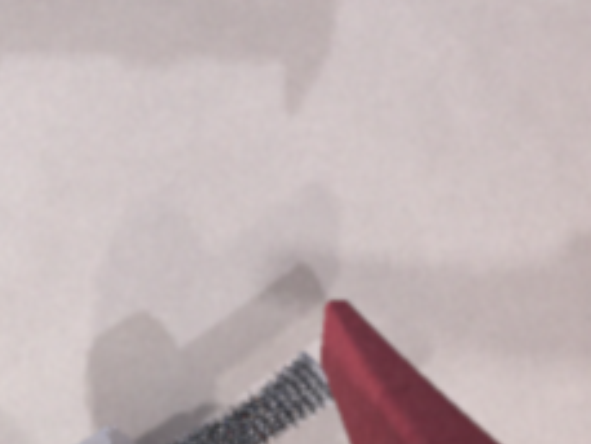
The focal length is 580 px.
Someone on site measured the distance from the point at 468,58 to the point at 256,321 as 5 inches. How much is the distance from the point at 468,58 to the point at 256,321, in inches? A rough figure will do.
5 inches
